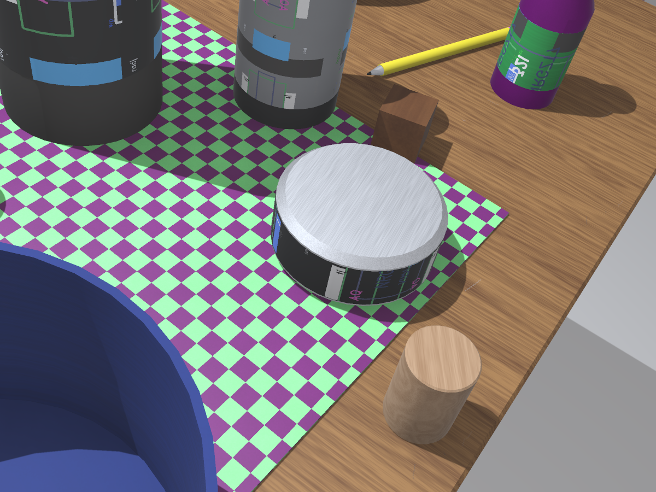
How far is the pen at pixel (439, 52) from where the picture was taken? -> 50.9 cm.
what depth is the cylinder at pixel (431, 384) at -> 28.9 cm.
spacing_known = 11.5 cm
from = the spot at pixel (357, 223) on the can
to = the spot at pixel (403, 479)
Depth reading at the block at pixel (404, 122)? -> 42.1 cm.
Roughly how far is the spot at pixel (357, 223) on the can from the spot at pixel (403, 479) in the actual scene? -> 11.5 cm.
